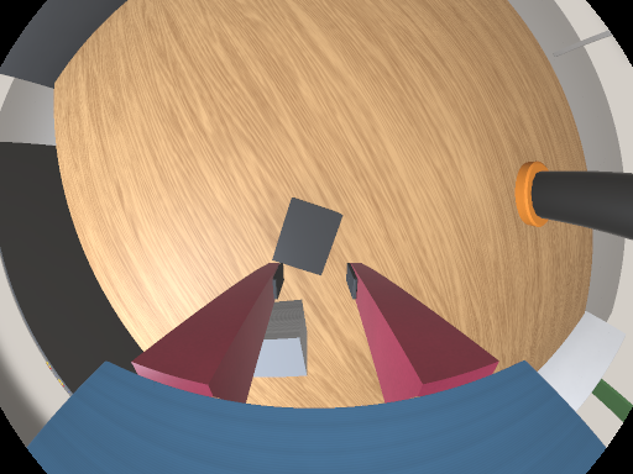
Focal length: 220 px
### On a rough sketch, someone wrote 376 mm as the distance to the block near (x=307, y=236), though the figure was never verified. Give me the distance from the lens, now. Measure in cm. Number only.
17.6

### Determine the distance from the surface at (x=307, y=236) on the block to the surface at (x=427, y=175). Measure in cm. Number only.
13.5

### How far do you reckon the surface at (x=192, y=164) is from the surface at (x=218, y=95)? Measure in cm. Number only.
7.6

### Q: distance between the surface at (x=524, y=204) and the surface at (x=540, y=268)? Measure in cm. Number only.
14.2

